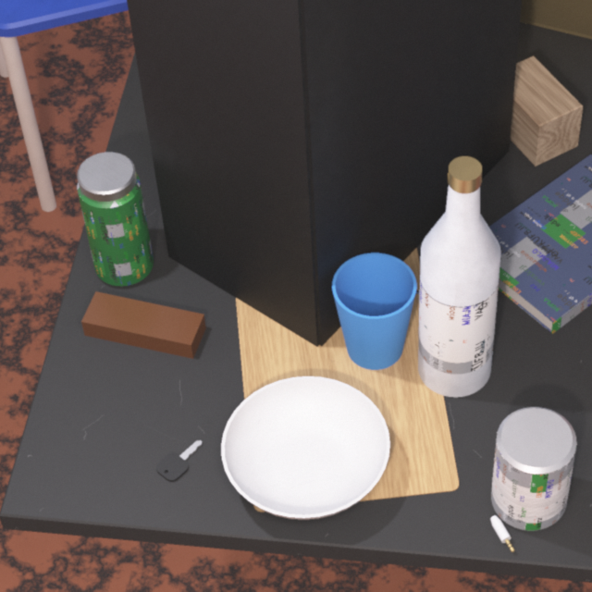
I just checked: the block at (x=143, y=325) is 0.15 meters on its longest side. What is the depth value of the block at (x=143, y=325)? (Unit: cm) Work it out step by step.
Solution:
Actual size = 15.0 cm (given)
Opposite edges: (86, 312), (202, 337)
Size in the image = sqrt((202 - 86)**2 + (337 - 312)**2) = 119 px
Focal length ~ 1630 px
Distance = focal length * actual size / size in the image = 1630 * 15.0 / 119 = 205.5 cm
